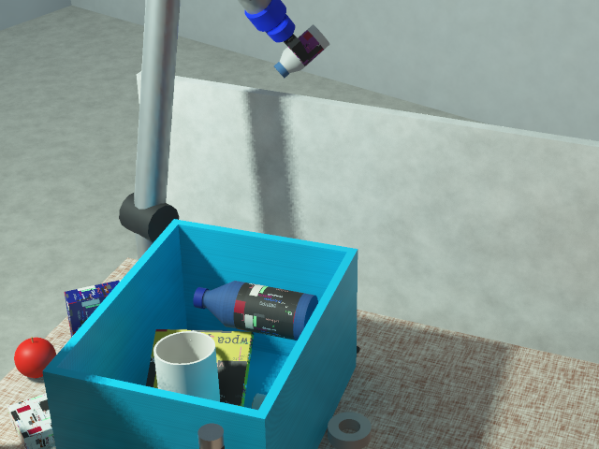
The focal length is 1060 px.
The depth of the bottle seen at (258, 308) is 1.49m.
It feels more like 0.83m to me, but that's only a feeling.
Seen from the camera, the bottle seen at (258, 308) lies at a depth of 1.49m.
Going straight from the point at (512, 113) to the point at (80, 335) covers 3.21m.
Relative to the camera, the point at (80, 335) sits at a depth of 1.41m.
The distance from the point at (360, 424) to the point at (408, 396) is 0.12m.
